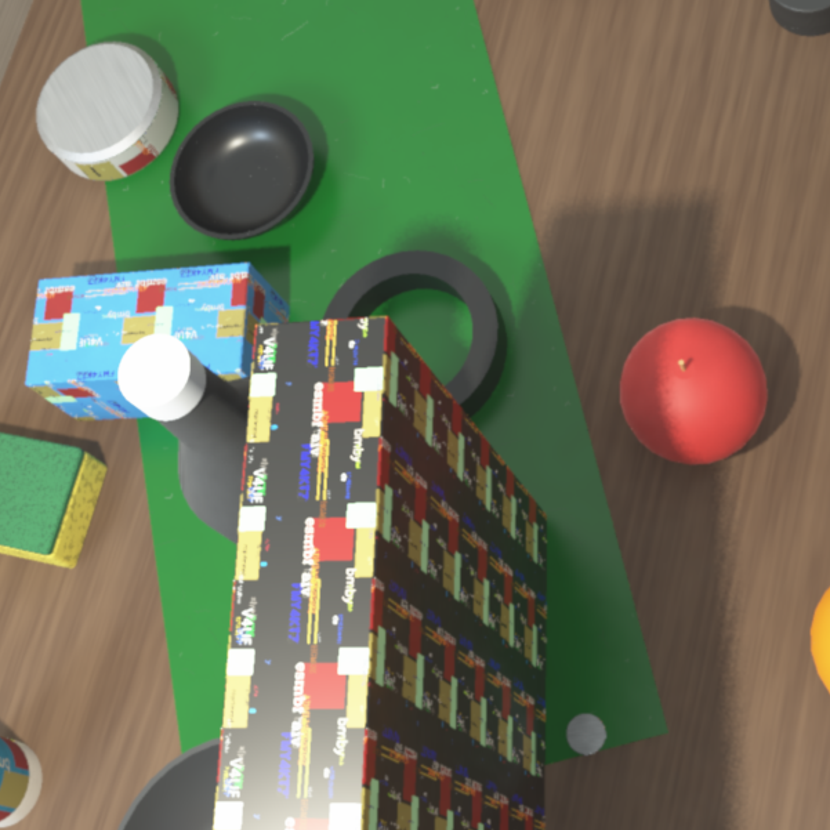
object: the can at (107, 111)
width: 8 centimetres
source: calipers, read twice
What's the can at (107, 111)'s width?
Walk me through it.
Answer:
True size ≈ 8.0 cm (as stated)
No estimate is needed, so the answer is 8.0 cm.
